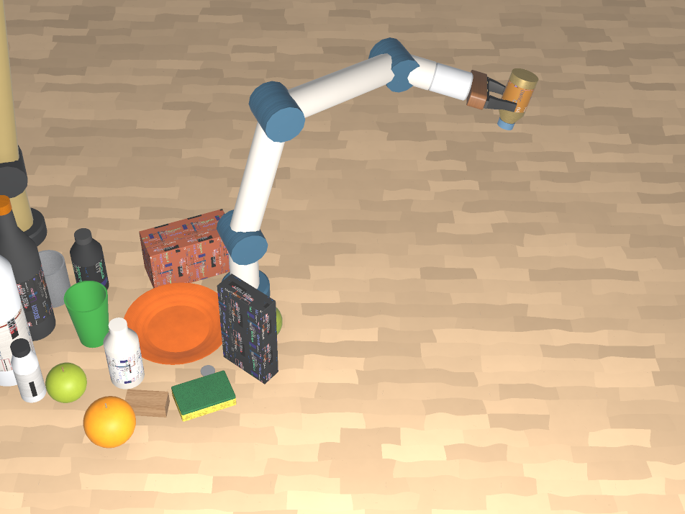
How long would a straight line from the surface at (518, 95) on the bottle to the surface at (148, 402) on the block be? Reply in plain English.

Roughly 0.83m in a straight line.

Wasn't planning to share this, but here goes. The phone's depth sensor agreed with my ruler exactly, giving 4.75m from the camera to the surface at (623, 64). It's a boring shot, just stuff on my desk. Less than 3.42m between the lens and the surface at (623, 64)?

no

